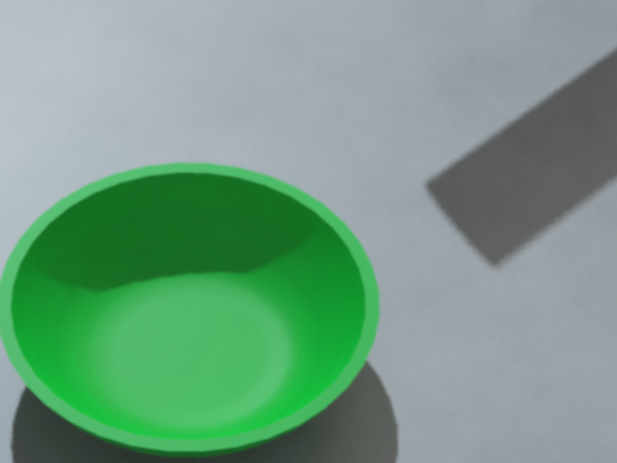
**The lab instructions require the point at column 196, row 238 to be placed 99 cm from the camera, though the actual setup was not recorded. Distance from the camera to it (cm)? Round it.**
63

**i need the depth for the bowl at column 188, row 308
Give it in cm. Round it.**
62

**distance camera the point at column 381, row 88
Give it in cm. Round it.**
67

